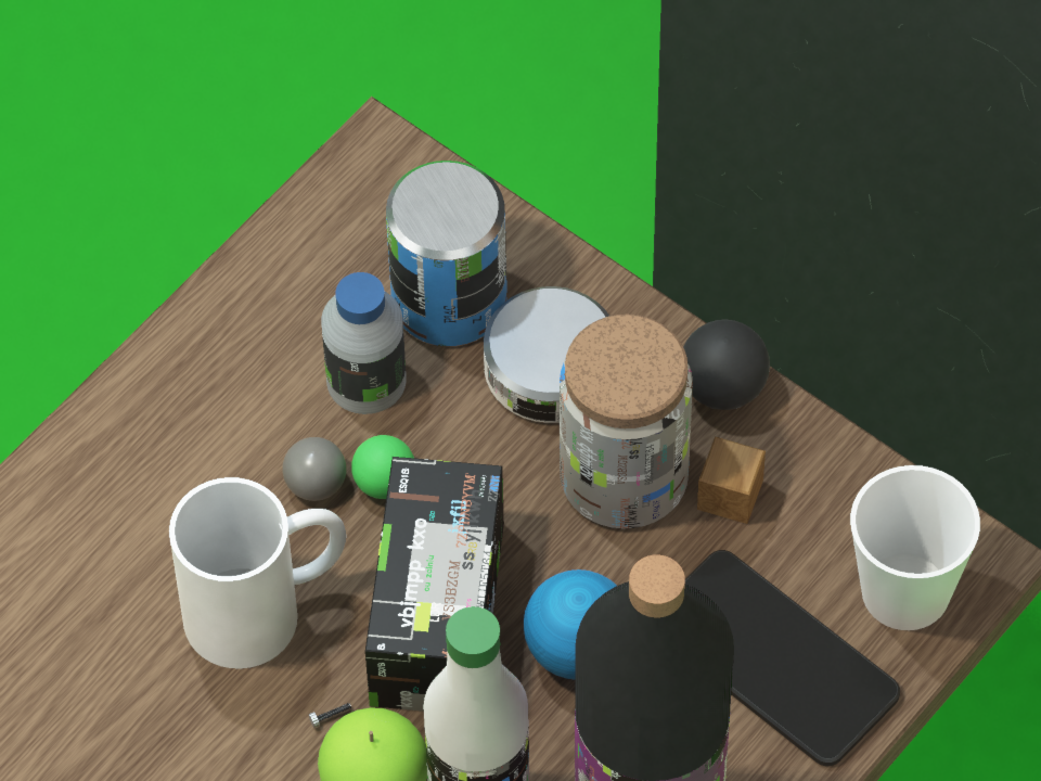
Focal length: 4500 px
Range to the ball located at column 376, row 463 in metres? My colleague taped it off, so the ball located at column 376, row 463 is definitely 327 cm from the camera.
3.27 m.
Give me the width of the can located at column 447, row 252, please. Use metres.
Roughly 0.09 m.
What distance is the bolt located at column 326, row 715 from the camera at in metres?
Roughly 3.21 m.
